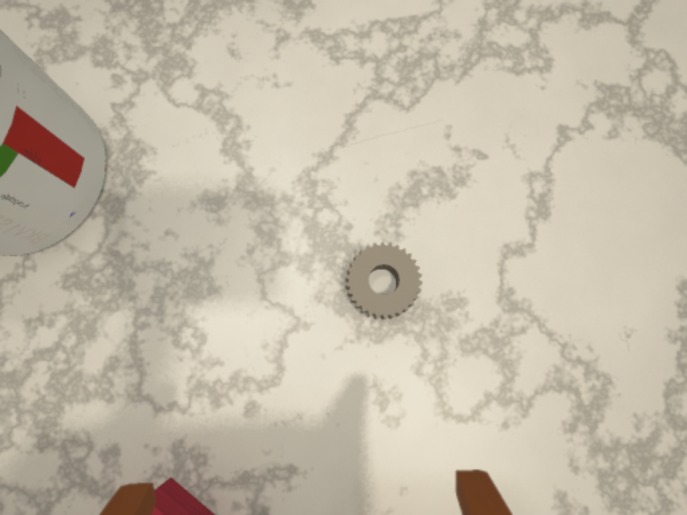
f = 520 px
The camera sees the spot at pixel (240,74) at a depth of 231 mm.
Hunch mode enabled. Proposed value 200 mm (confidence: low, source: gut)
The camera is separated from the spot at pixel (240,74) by 231 mm.
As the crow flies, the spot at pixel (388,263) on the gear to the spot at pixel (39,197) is 129 mm.
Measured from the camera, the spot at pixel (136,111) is 227 mm away.
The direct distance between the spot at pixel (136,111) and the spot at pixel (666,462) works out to 263 mm.
